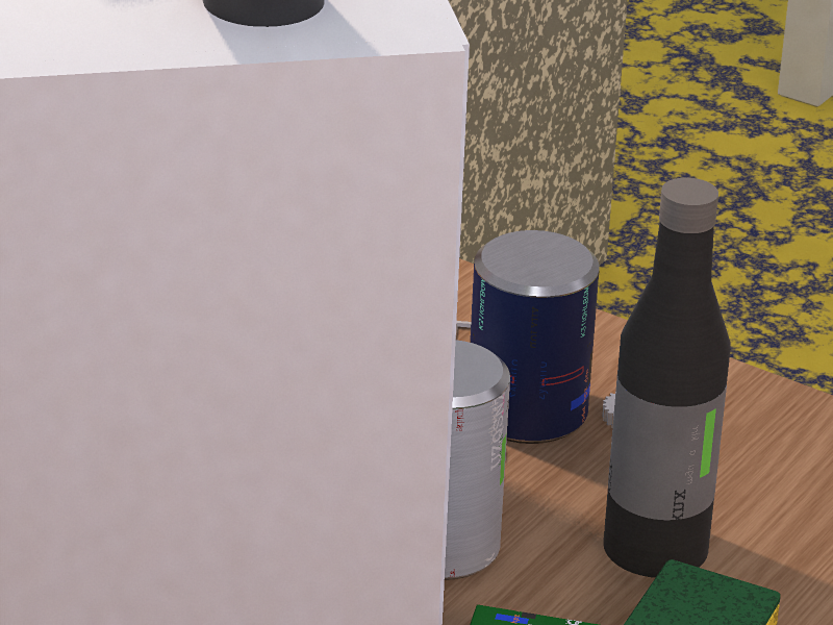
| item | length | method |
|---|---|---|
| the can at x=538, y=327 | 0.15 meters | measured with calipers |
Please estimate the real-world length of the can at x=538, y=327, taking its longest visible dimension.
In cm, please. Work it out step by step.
Actual span ≈ 15.0 cm, as given
So the length is 15.0 cm.
